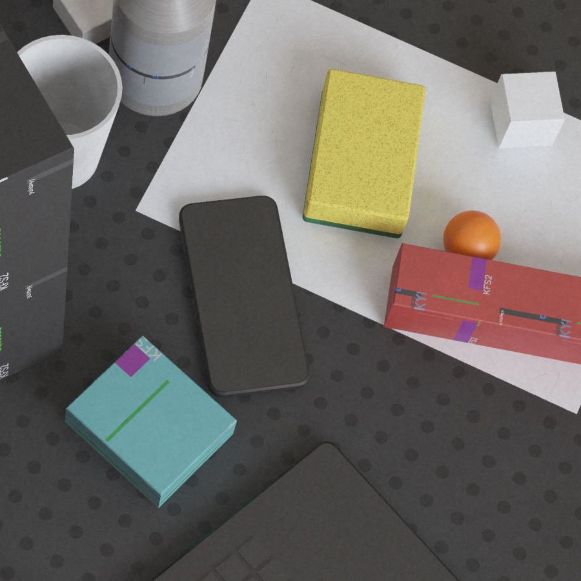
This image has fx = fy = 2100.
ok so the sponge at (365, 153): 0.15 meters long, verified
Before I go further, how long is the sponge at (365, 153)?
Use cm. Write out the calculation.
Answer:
True span ~ 15.0 cm (as stated)
So the length is 15.0 cm.
